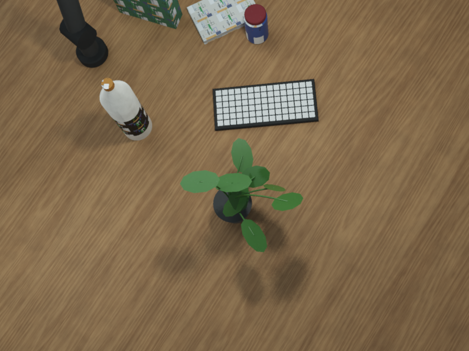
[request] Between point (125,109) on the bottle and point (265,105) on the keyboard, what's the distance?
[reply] roughly 0.42 m
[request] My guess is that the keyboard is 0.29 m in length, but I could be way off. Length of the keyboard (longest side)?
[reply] roughly 0.3 m
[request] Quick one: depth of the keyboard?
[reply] roughly 1.75 m
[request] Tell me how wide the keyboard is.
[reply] roughly 0.13 m
